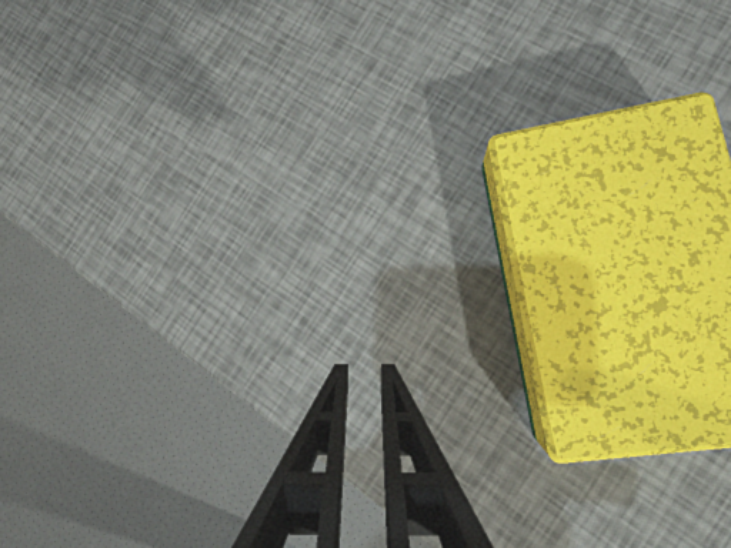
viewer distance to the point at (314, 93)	18.6 centimetres
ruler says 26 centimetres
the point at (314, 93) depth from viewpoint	26 centimetres
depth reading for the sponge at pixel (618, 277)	18.7 centimetres
